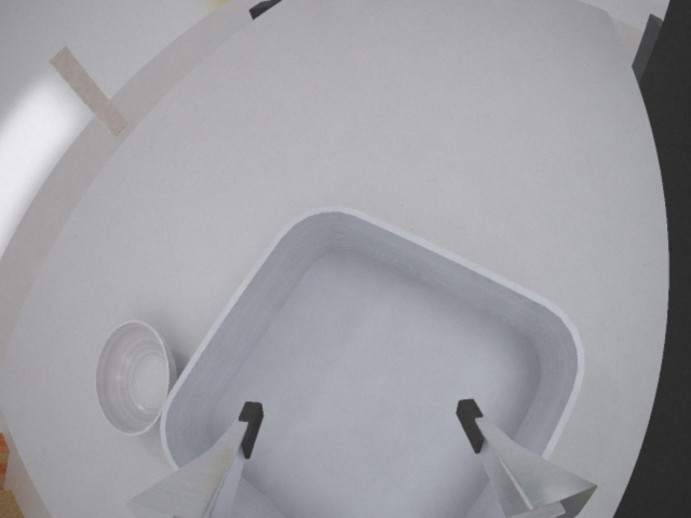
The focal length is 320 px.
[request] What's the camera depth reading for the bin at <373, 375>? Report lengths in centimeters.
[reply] 28.9
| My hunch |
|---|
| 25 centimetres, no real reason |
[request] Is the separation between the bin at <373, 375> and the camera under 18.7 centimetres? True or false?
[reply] False.
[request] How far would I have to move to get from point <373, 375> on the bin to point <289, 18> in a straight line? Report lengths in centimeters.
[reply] 90.9
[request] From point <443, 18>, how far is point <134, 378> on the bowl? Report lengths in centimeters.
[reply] 90.4
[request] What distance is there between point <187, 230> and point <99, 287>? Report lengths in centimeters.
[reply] 19.9
